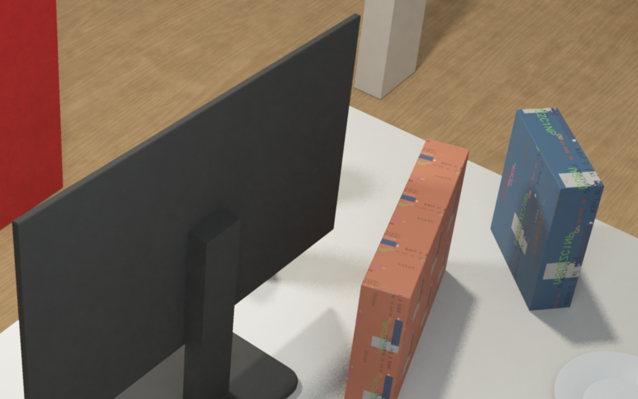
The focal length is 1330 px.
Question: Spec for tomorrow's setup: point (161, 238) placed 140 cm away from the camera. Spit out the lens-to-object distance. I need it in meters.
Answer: 1.37

